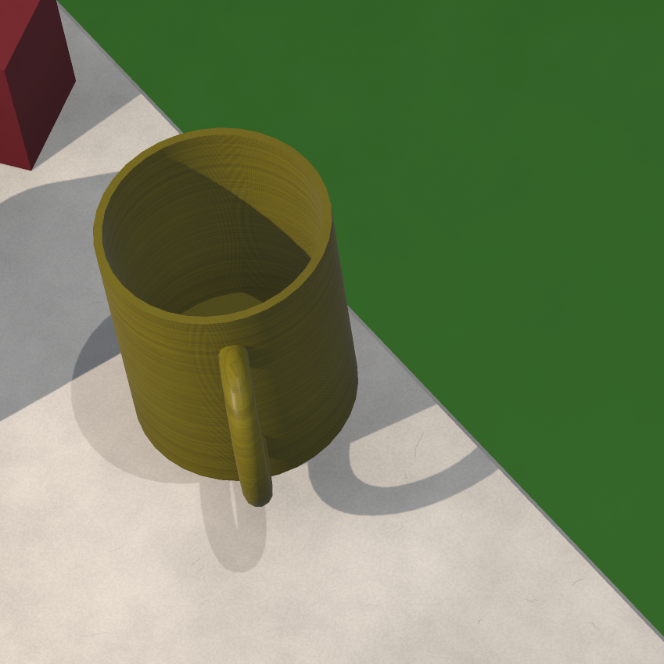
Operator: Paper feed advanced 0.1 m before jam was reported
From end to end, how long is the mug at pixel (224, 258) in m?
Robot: Maybe 0.13 m.
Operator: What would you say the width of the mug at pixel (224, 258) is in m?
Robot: My estimate is 0.08 m.
